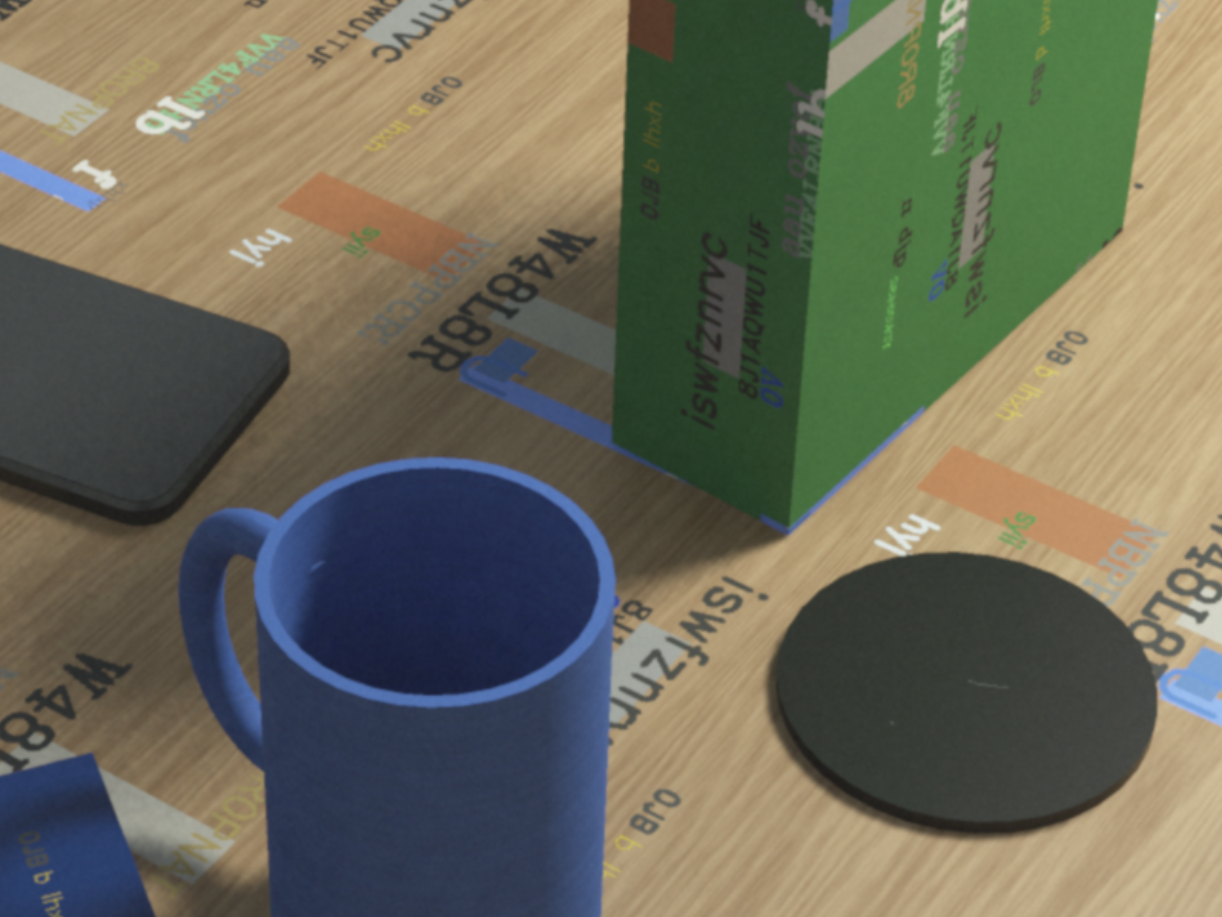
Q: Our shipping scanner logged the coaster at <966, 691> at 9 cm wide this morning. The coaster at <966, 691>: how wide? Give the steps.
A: Physical size = 9.0 cm (your figure)
There's nothing to calculate: the width is 9.0 cm.
